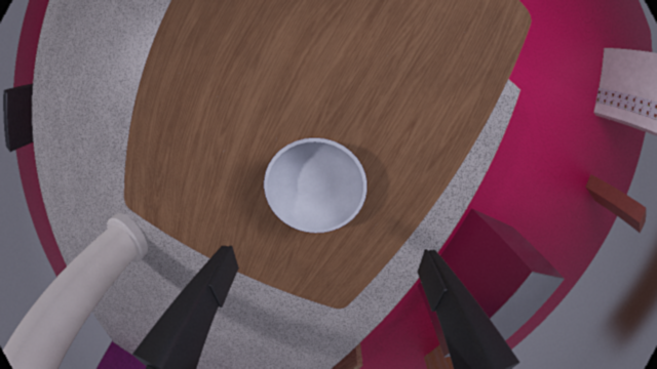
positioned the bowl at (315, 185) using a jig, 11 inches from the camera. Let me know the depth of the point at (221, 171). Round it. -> 11 inches
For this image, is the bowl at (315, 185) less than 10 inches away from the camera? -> Nope
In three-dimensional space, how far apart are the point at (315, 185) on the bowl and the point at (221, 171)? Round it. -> 5 inches
